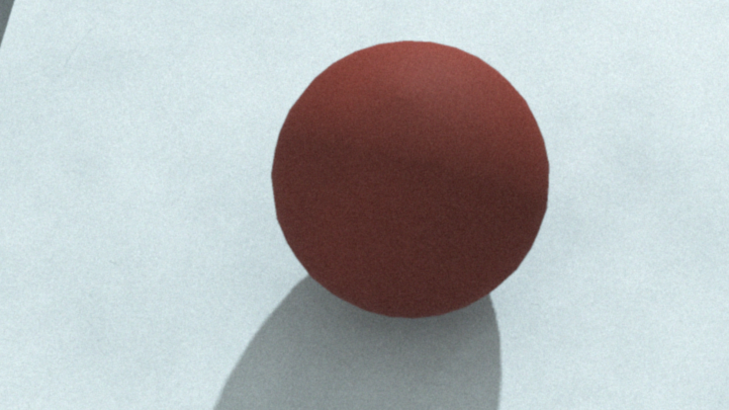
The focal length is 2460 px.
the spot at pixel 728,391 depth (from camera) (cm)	50.2
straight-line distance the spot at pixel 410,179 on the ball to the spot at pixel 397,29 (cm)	9.6
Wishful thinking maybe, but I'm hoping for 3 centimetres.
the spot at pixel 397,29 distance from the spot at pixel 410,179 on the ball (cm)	9.6
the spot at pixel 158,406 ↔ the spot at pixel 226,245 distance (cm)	4.2
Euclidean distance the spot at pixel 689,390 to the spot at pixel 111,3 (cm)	16.6
